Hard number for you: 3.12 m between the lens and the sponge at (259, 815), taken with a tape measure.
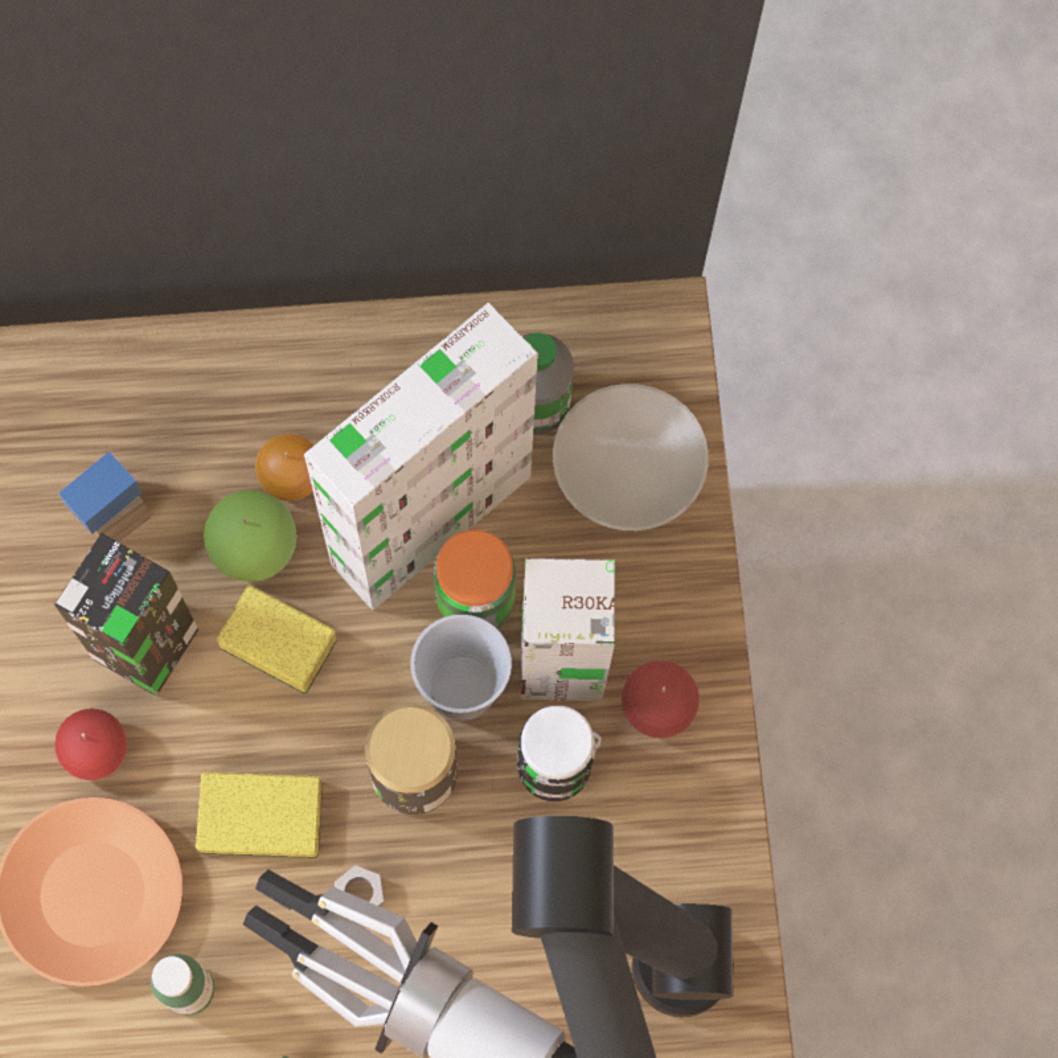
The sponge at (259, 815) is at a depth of 3.12 m.
